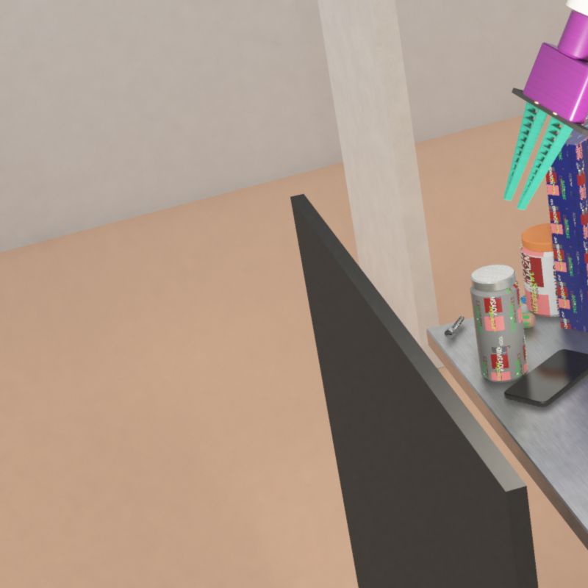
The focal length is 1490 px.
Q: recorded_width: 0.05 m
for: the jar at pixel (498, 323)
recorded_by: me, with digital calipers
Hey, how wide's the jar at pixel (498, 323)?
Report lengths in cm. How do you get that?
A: Real span ≈ 5.0 cm, as given
There's nothing to calculate: the width is 5.0 cm.
